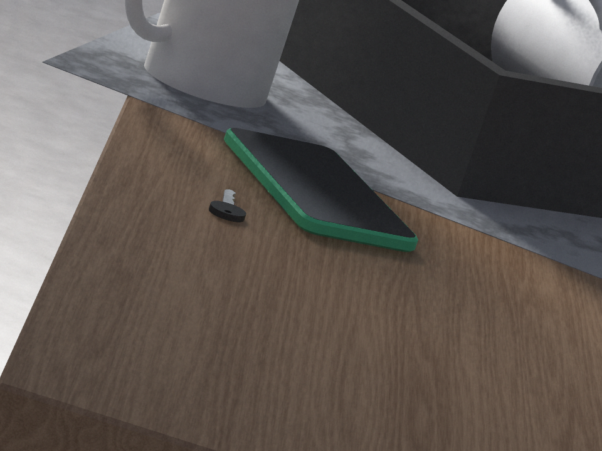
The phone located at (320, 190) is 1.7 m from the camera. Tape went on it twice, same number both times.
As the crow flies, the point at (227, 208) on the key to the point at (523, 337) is 0.19 m.
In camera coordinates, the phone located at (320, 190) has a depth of 1.7 m.
